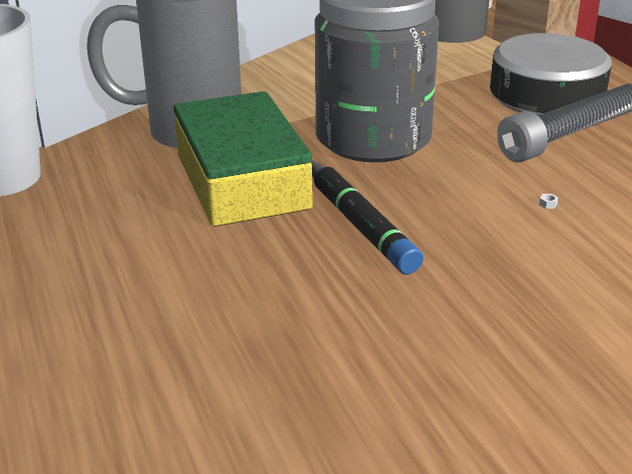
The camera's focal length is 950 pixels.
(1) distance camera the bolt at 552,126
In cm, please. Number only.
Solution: 62
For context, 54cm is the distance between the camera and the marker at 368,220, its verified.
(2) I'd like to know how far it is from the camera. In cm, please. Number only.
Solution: 54
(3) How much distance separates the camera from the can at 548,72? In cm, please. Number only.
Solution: 67
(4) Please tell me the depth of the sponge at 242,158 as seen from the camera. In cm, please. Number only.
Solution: 55
